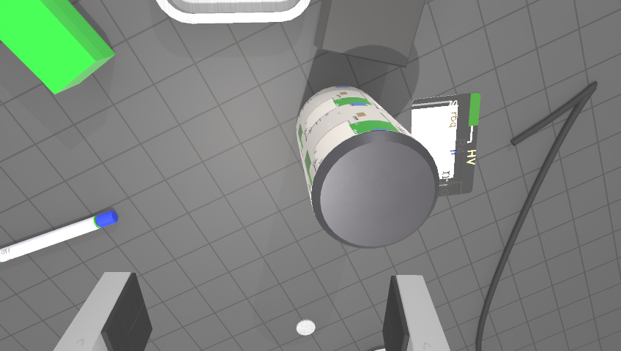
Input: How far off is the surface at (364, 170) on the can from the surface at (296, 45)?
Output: 133mm
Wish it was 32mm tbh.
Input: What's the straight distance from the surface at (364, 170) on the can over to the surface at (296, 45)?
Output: 133mm
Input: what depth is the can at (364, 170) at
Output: 197mm
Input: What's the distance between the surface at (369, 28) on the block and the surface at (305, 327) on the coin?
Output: 274mm
